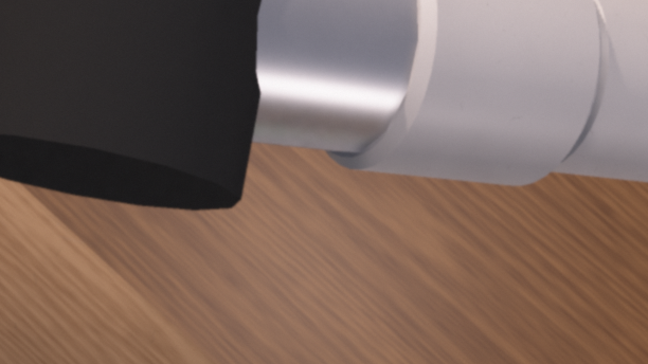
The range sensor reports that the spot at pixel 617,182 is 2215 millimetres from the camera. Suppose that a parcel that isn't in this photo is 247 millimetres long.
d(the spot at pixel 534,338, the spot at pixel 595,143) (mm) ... 1508
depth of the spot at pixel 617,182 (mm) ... 2215
